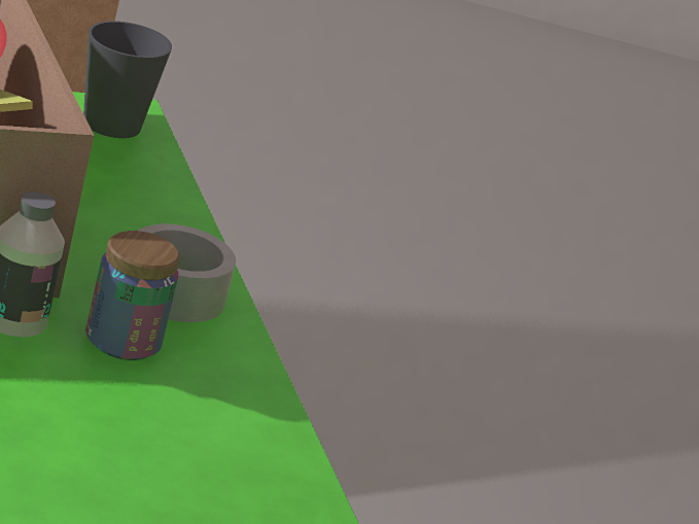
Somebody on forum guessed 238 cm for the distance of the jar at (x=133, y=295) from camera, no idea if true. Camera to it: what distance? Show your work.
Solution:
Actual span: about 11.4 cm
Edge pixels: (119, 358), (147, 233)
Apparent span = sqrt((147 - 119)^2 + (358 - 233)^2) = 128 px
Focal length: about 2120 px
Depth = focal length * actual span / apparent span = 2120 * 11.4 / 128 = 188.8 cm
